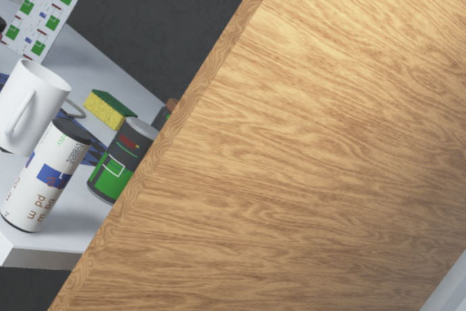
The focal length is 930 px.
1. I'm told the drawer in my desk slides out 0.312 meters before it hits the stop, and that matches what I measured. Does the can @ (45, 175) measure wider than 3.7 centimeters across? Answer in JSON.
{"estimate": true}
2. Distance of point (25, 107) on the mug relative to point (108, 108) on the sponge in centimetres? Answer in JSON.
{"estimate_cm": 51.3}
